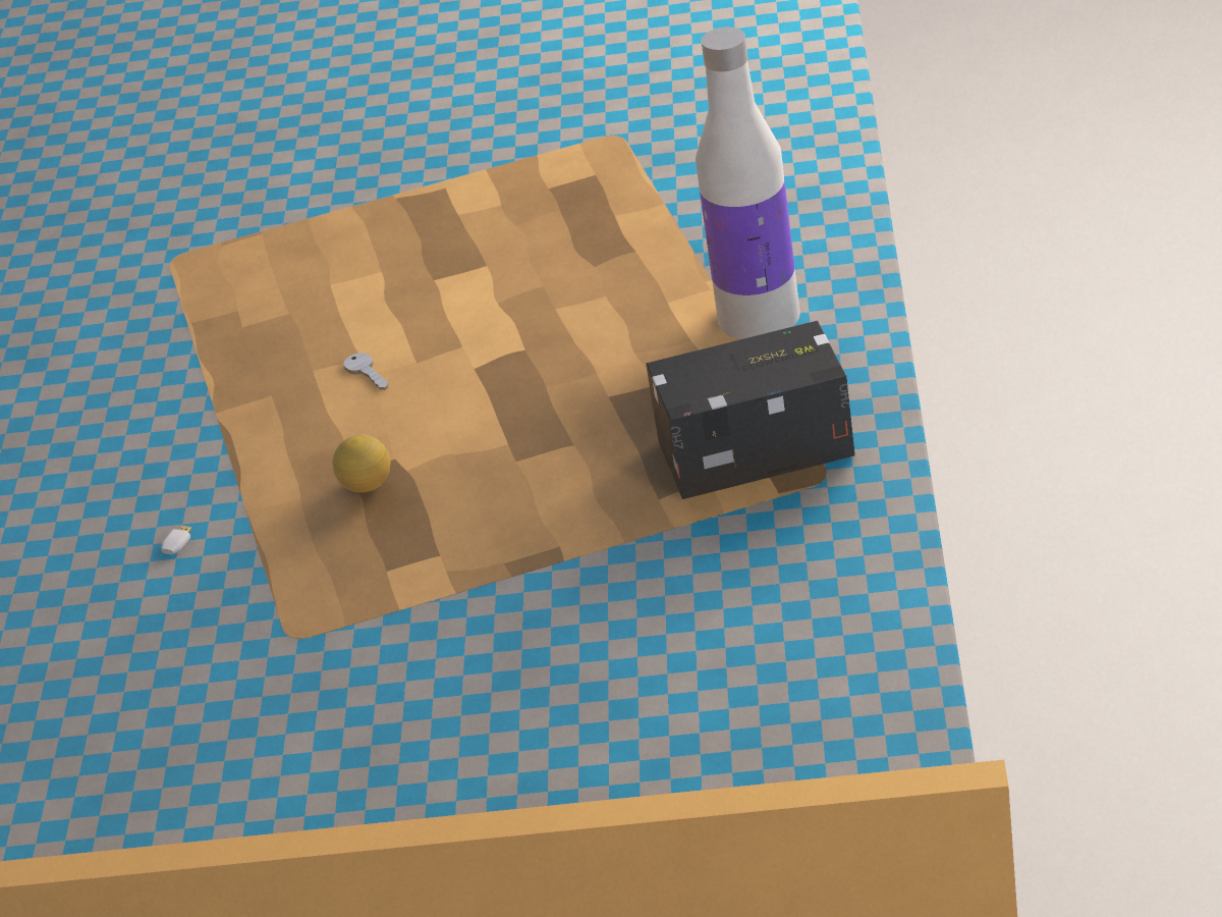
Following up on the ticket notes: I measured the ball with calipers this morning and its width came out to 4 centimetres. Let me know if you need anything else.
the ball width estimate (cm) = 4
